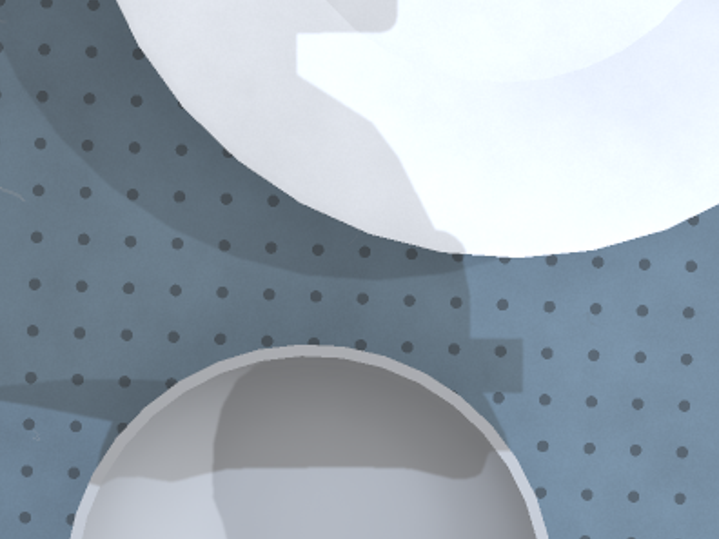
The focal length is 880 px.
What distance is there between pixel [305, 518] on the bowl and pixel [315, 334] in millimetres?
56mm
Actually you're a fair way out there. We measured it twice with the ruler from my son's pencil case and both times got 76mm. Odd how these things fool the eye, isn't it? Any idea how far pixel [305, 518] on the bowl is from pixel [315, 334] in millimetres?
76mm
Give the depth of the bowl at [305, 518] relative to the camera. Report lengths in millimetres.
372mm
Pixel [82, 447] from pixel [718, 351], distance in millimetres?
272mm
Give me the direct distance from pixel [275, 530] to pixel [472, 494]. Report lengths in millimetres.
85mm
